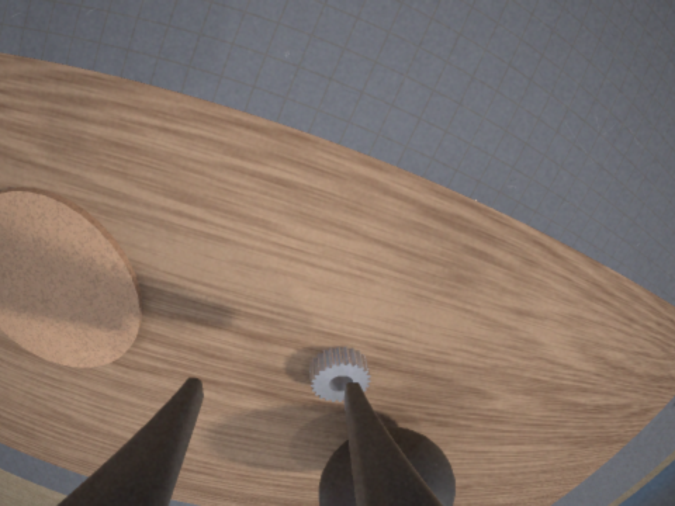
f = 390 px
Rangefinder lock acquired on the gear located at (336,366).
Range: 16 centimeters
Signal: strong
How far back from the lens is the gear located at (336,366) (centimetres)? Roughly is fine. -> According to the information above, 16 centimeters.
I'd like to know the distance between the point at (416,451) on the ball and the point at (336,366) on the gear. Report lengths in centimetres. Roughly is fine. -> Straight line: 6 centimeters.
